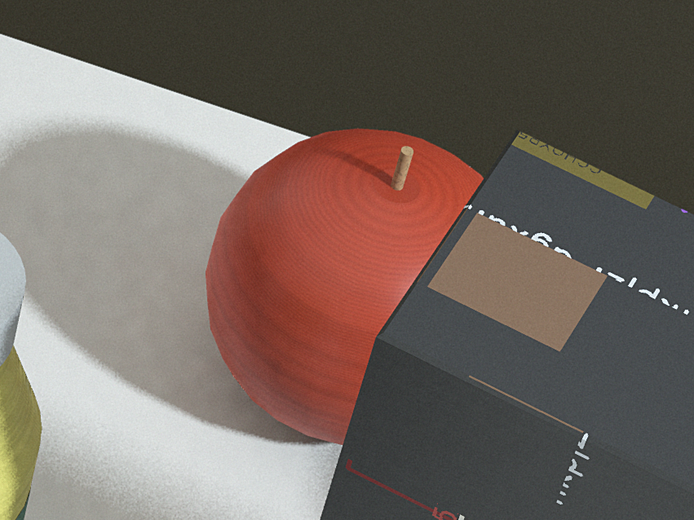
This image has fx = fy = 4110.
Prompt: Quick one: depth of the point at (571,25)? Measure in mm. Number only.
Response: 1210

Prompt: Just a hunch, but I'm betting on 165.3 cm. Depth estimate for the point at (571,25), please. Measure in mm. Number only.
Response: 1210

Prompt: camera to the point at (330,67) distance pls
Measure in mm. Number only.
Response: 1246

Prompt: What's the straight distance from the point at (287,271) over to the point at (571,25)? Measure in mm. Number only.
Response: 412

